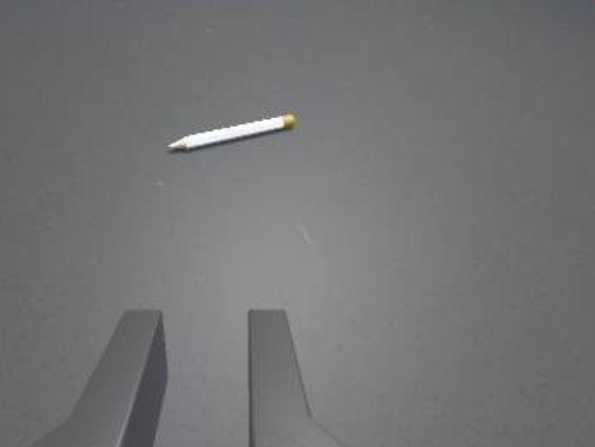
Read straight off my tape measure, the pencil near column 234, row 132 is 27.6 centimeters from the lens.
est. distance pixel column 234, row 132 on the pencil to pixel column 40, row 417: 19 centimeters
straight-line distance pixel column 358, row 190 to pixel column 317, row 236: 4.9 centimeters
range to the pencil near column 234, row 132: 27.6 centimeters
